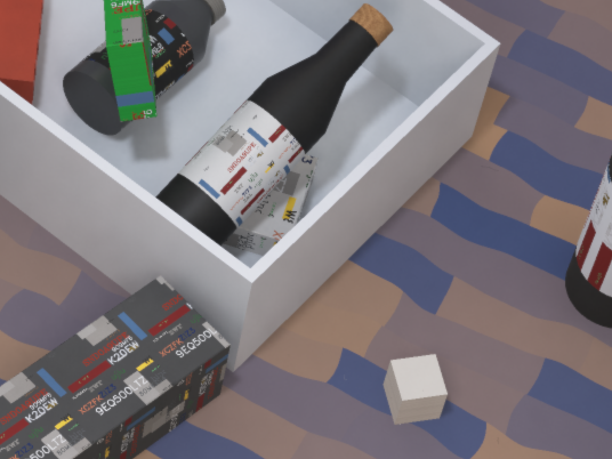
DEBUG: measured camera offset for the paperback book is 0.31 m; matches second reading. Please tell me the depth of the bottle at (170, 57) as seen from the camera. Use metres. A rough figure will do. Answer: 2
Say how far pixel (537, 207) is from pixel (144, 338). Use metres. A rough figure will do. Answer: 0.4
